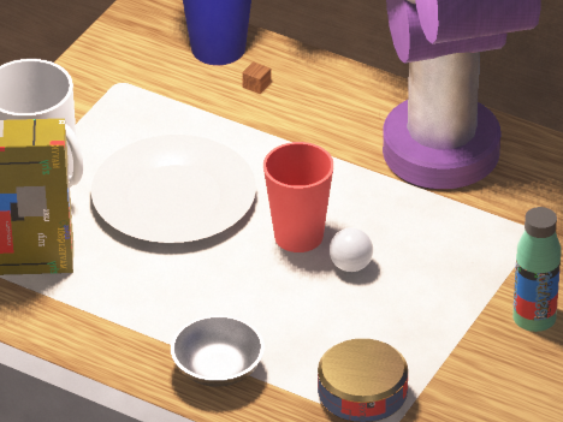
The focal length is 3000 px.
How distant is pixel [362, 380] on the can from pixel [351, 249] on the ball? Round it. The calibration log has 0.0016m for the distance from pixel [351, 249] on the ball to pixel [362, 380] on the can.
That 0.0016m doesn't fit this picture. I'd estimate 0.2m.
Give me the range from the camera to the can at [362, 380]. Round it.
2.8m
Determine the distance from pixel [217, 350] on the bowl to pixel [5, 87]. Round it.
0.4m
